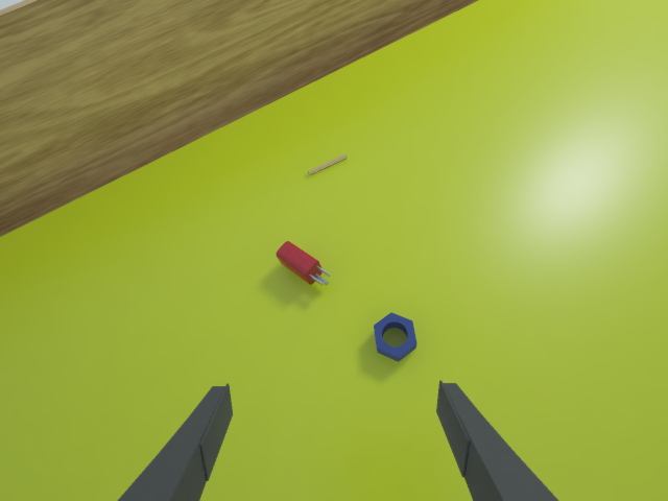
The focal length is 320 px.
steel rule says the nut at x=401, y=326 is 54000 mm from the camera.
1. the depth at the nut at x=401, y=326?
It looks closer to 321 mm, so I'd double-check that 54000 mm.
